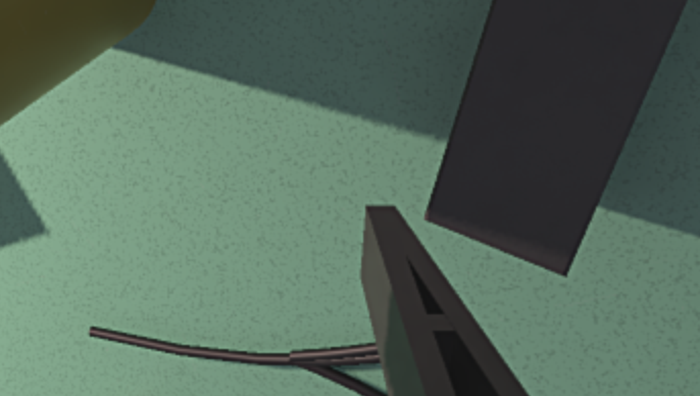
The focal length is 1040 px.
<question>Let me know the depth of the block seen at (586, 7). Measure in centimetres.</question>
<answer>24.6 cm</answer>
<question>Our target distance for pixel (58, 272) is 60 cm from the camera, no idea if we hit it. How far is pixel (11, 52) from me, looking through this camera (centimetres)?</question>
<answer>26.3 cm</answer>
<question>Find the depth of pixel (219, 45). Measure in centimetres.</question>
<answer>33.4 cm</answer>
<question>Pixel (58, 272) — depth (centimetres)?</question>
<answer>42.1 cm</answer>
